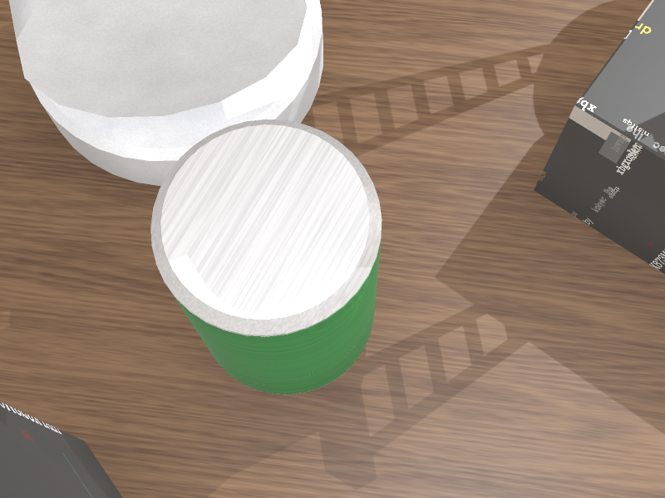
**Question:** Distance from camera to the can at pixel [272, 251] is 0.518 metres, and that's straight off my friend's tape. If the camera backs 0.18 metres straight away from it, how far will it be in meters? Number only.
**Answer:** 0.698

